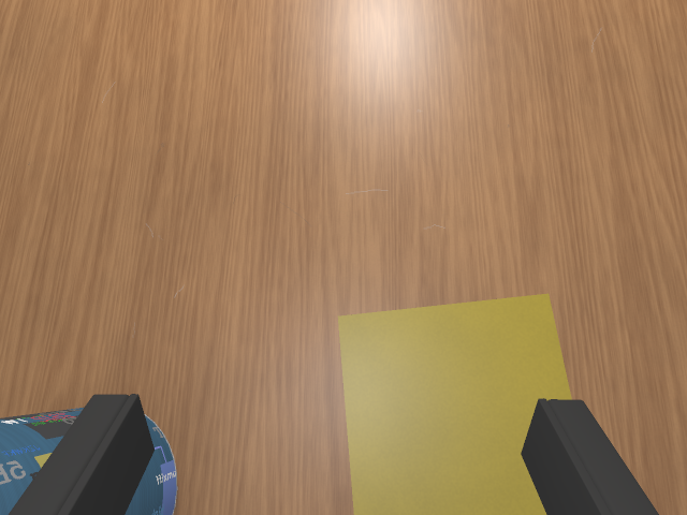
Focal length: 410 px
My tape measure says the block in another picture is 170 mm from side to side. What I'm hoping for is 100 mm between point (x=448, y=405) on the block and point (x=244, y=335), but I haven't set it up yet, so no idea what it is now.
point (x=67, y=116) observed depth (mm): 252
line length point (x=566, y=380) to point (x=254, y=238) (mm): 150
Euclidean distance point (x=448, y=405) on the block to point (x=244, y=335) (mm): 112
